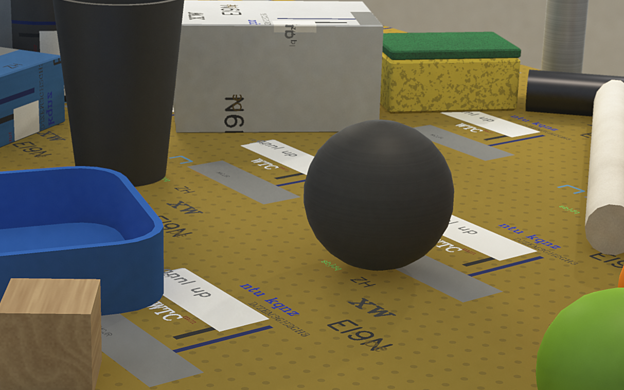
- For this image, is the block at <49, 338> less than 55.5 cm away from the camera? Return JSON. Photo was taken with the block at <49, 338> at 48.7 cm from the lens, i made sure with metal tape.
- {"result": true}
